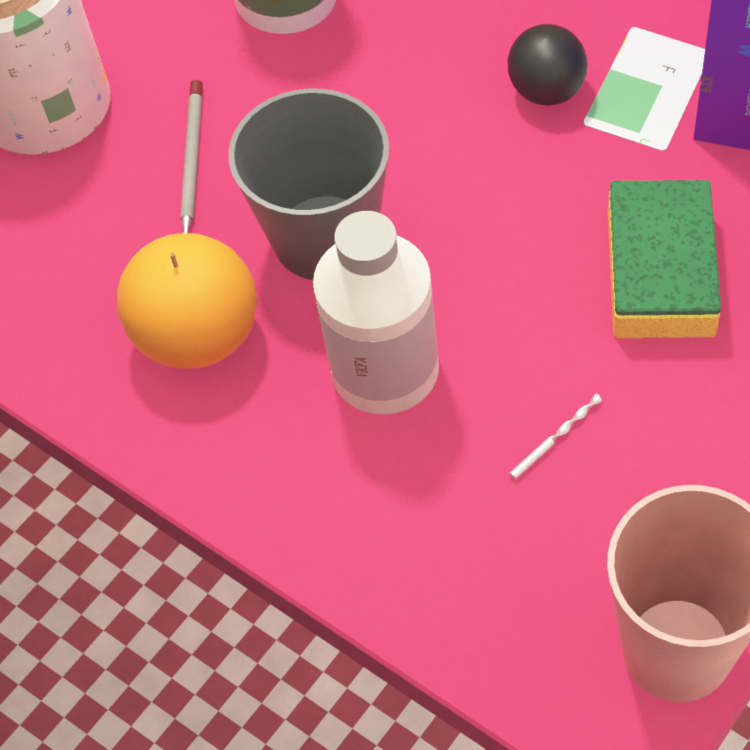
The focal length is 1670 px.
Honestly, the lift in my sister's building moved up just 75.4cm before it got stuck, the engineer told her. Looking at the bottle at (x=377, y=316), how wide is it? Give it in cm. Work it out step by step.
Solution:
Depth ≈ 84.8 cm
Opposite edges: (319, 319), (432, 305)
Apparent span = √((432 - 319)² + (319 - 305)²) = 114 px
True span = depth · apparent span / focal length = 84.8 · 114 / 1670 = 5.8 cm
